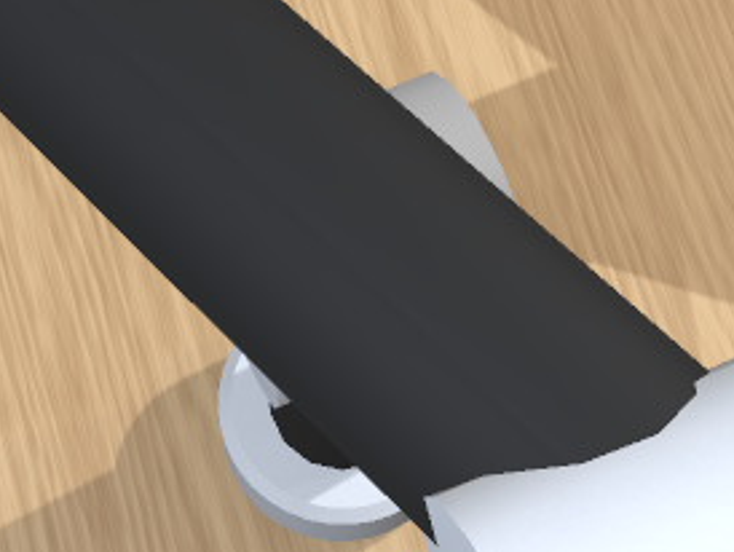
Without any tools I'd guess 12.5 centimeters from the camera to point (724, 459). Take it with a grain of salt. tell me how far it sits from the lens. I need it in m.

0.216

